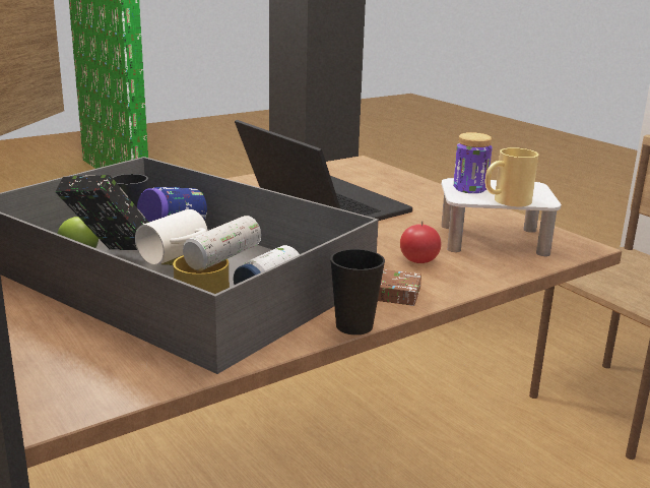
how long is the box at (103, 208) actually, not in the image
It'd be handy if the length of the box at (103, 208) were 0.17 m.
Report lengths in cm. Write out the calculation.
Distance ≈ 135.2 cm
Edge pixels: (75, 176), (135, 239)
Apparent size = sqrt((135 - 75)^2 + (239 - 176)^2) = 87 px
Focal length ≈ 770 px
Real size = distance * apparent size / focal length = 135.2 * 87 / 770 = 15.3 cm
